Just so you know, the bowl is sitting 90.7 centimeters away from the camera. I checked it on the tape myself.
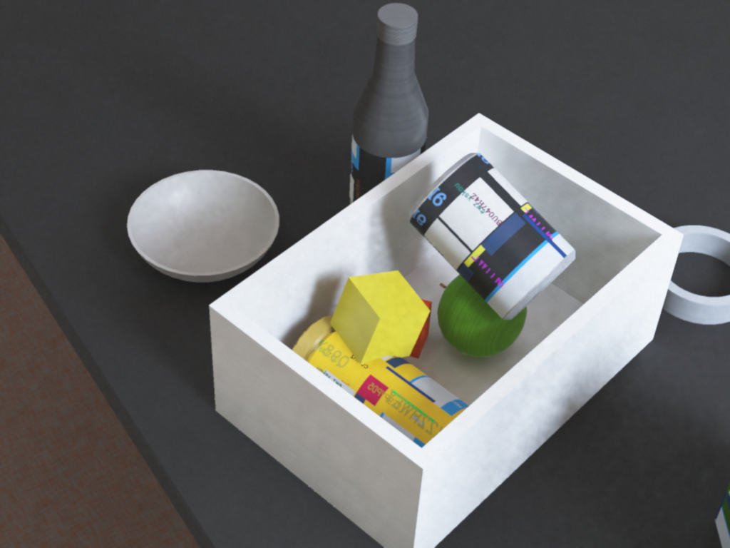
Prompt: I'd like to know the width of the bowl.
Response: 9.7 centimeters

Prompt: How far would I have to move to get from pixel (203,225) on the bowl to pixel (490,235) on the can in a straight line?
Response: 23.5 centimeters

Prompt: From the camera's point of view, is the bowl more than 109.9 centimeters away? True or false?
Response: false

